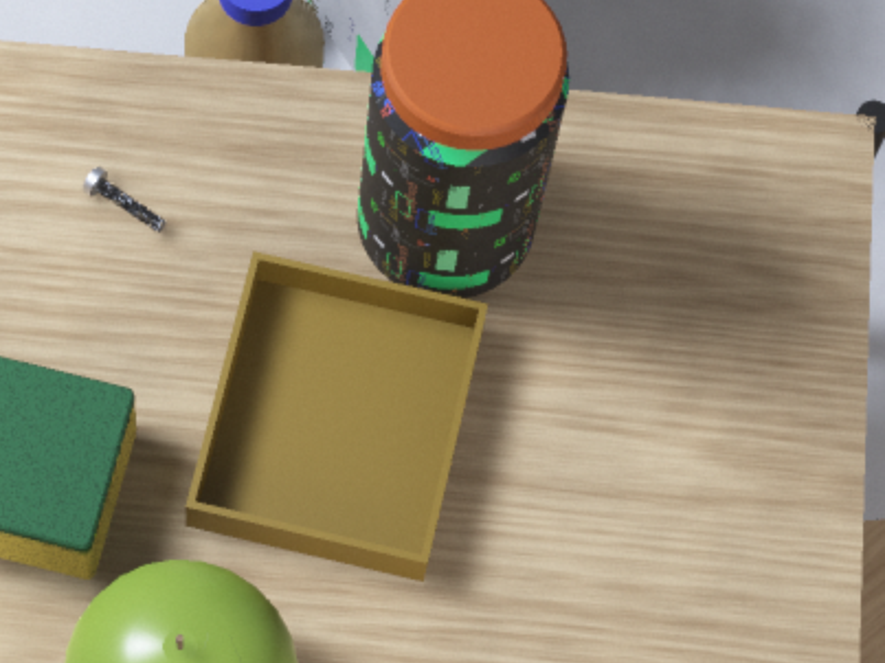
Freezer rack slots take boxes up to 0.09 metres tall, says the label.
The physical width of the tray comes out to 0.09 metres.
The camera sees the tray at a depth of 1.12 metres.
